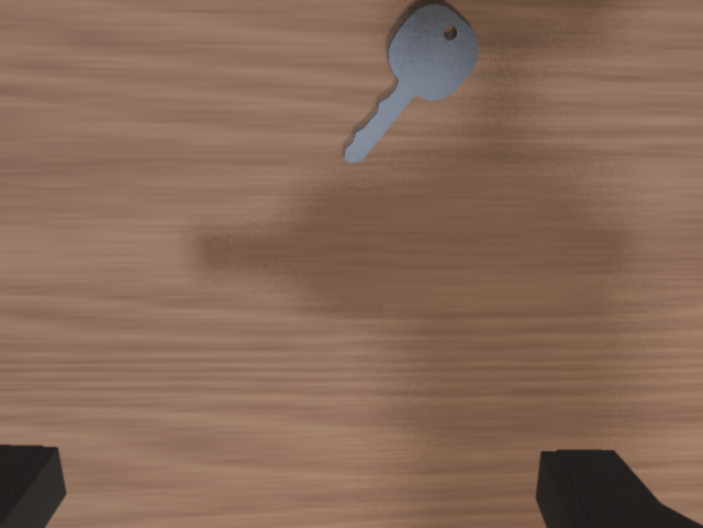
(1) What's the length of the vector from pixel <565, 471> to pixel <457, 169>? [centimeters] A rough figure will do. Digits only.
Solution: 12
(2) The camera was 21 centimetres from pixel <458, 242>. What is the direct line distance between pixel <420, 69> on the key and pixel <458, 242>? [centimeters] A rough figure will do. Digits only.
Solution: 6
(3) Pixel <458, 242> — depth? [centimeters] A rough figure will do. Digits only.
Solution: 21
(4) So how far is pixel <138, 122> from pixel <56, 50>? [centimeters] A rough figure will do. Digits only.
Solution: 3
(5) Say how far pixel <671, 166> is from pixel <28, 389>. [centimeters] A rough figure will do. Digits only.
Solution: 23
